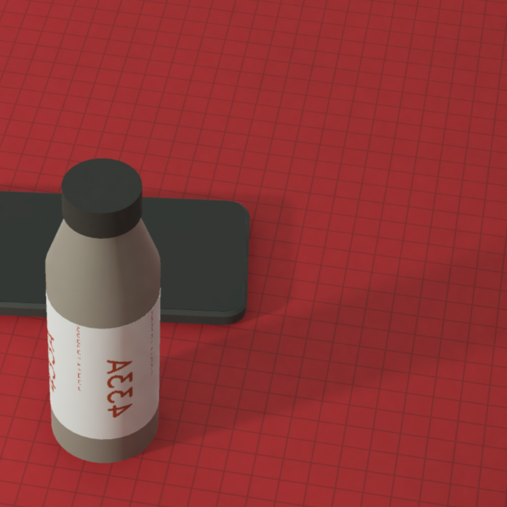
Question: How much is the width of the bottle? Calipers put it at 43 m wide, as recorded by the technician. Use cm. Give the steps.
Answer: 43 m can't be right, so I'll go by the picture.
Distance ~ 83.9 cm
Edges: (47, 310), (159, 310)
Size in the image = 159 - 47 = 112 px
Focal length ~ 2170 px
Real size = distance * size in the image / focal length = 83.9 * 112 / 2170 = 4.3 cm
